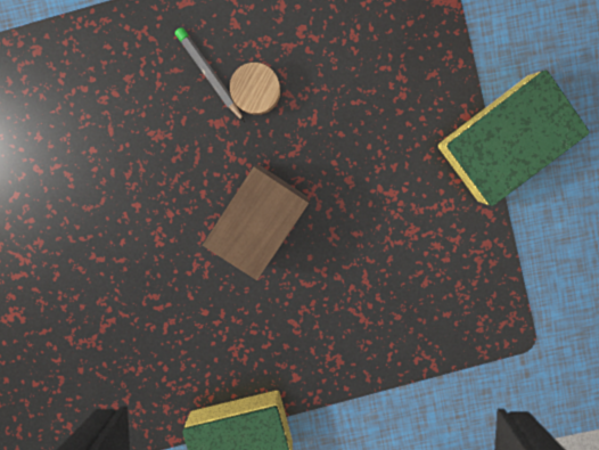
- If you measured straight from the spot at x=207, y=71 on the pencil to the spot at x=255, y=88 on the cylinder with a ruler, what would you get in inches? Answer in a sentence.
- The segment joining the spot at x=207, y=71 on the pencil and the spot at x=255, y=88 on the cylinder has a length of 1.8 in.
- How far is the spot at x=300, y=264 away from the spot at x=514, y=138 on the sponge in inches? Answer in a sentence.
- Taking depth into account, the spot at x=514, y=138 on the sponge and the spot at x=300, y=264 are 8.3 in apart.
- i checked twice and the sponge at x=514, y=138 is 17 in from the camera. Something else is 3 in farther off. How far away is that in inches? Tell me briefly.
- That comes to 20 in.
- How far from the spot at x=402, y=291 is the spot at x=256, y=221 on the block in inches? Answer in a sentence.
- A straight line from the spot at x=256, y=221 on the block to the spot at x=402, y=291 would be 6.2 in long.
